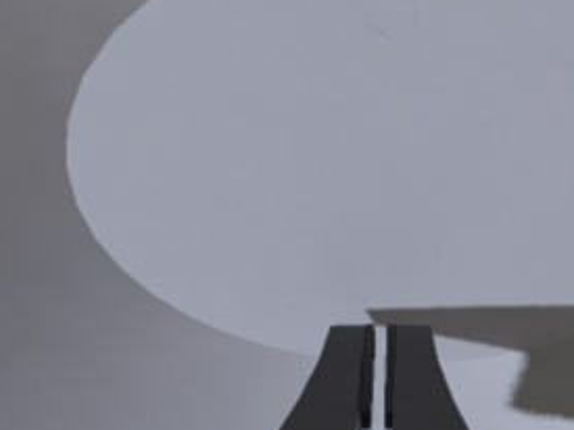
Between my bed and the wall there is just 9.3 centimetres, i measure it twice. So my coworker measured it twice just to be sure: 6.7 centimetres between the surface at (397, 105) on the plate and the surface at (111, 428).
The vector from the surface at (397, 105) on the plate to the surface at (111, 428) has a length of 6.7 centimetres.
